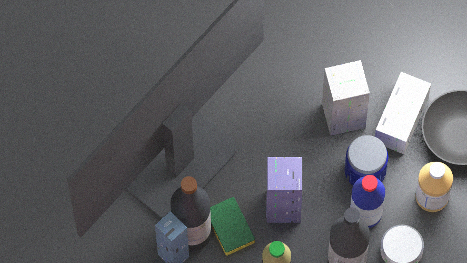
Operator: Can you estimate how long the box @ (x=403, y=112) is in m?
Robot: Around 0.15 m
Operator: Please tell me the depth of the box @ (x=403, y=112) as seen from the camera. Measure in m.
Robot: Around 5.47 m
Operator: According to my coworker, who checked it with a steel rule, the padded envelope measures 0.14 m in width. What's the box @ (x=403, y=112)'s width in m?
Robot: Around 0.07 m
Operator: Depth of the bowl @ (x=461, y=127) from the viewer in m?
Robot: Around 5.54 m
